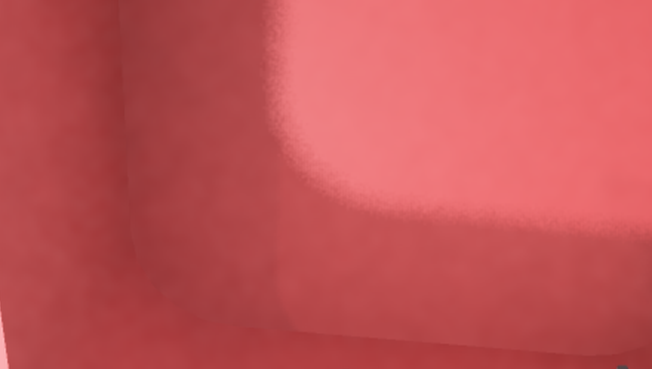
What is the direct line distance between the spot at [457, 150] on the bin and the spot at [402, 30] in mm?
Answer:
35
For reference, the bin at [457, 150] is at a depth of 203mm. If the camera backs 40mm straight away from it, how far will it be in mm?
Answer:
243
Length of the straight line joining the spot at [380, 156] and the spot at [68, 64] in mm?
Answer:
78
